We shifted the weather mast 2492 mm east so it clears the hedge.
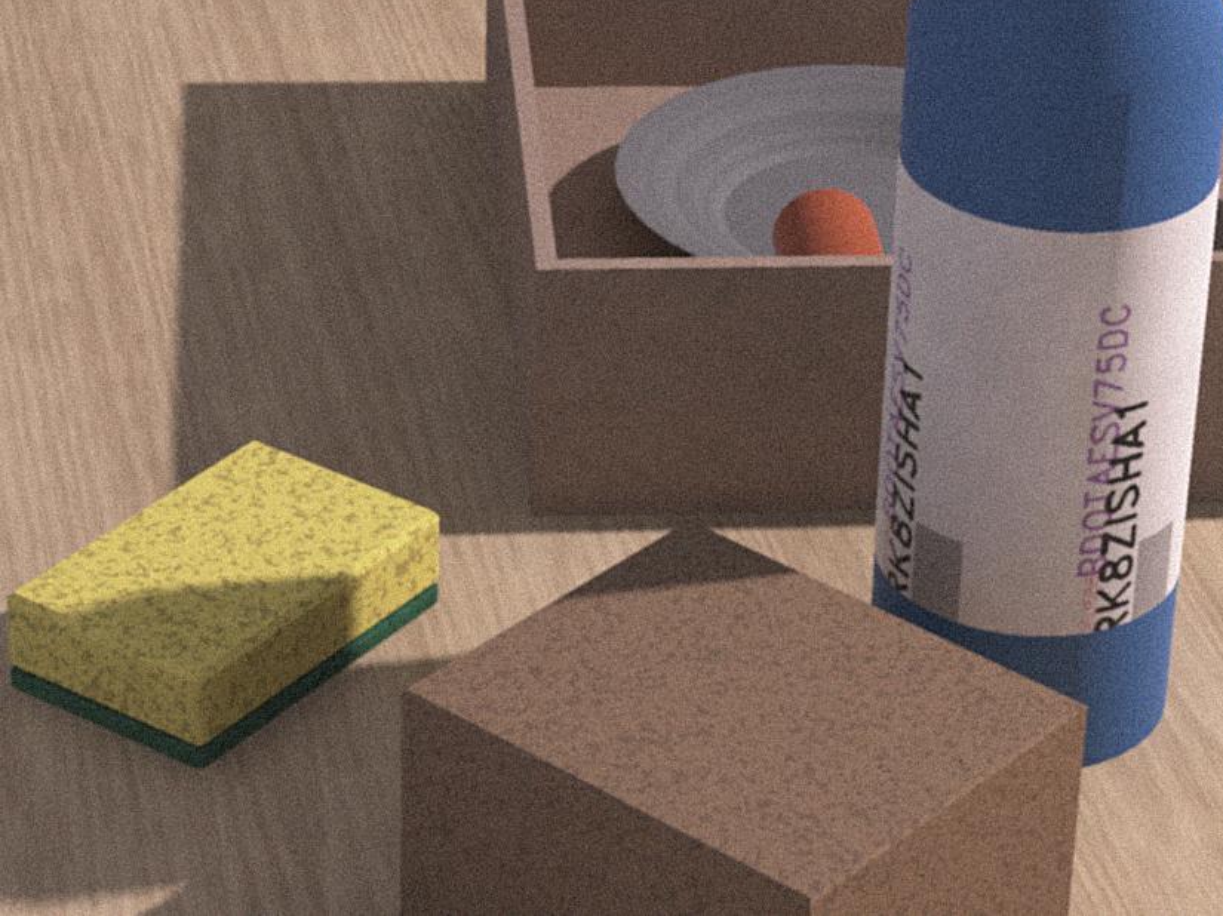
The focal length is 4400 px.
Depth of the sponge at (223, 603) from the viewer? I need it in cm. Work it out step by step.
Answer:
Real size: about 10.1 cm
Endpoints: (65, 709), (388, 493)
Apparent size = sqrt((388 - 65)^2 + (709 - 493)^2) = 389 px
Depth = focal length * real size / apparent size = 4400 * 10.1 / 389 = 114.2 cm
